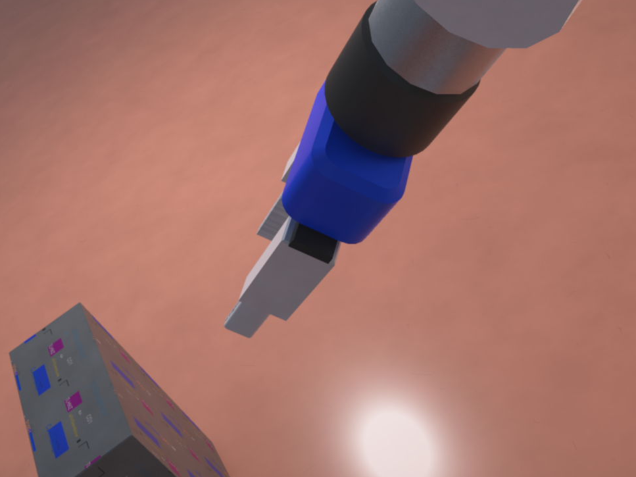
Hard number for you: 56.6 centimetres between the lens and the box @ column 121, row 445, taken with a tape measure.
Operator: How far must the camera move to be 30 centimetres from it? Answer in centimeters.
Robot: 26.6 centimetres
